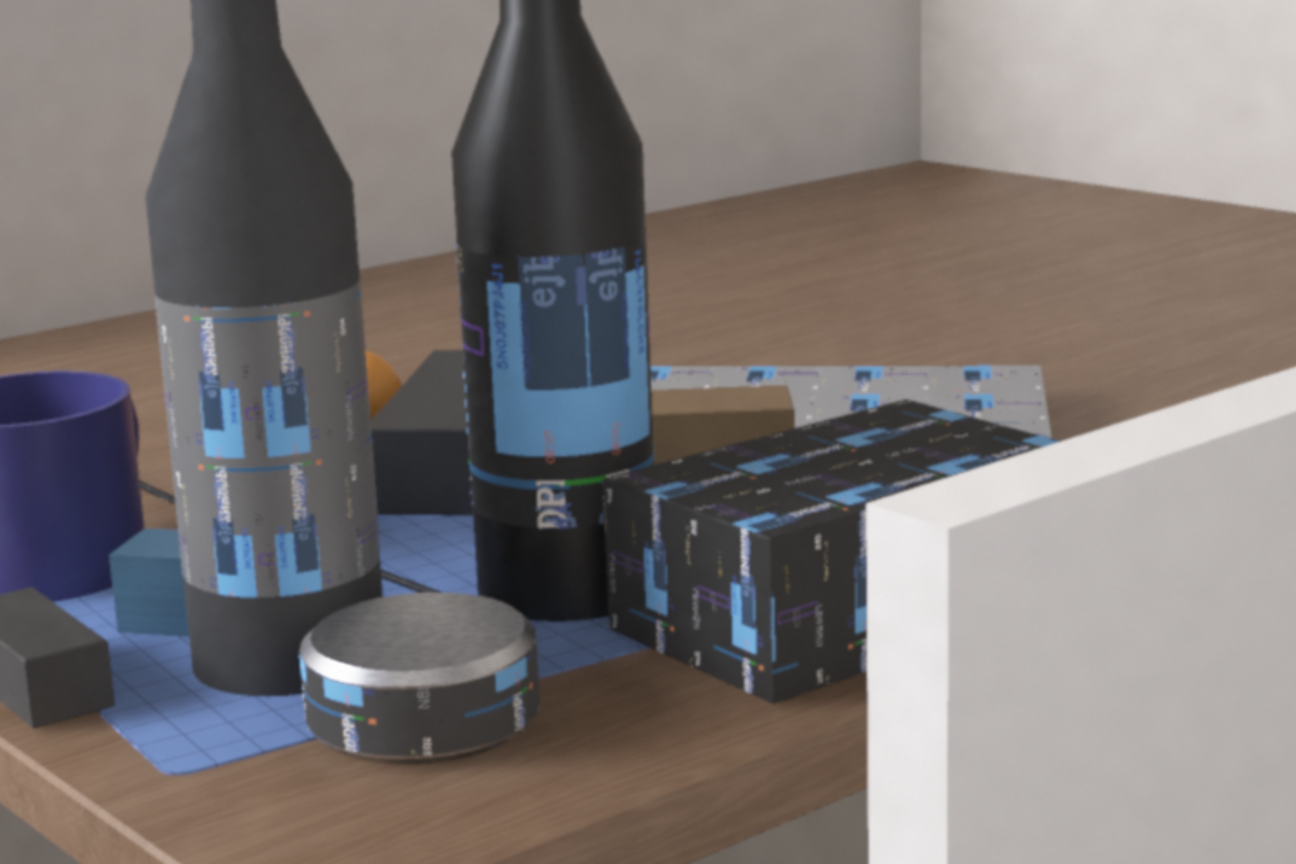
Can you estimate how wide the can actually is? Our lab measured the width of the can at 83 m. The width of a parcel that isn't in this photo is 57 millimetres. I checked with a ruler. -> I think there's been a mix-up: it looks like 83 millimetres, not 83 m.
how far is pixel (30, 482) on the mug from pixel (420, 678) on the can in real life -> That's roughly 251 millimetres.
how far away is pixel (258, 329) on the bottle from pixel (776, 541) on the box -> It's about 200 millimetres.
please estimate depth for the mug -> About 933 millimetres from the camera.
